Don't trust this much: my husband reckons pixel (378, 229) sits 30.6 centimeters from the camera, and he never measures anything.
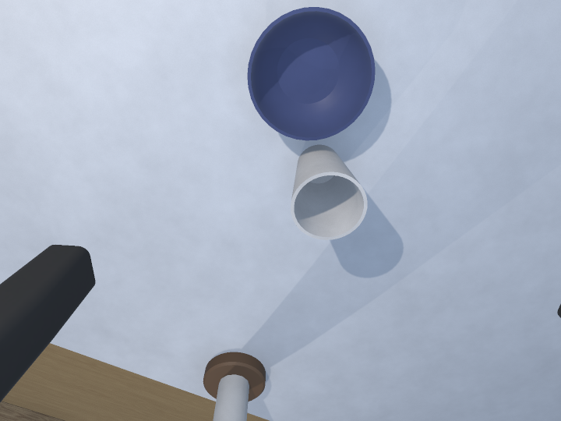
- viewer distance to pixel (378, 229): 45.3 centimeters
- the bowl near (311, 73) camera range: 36.6 centimeters
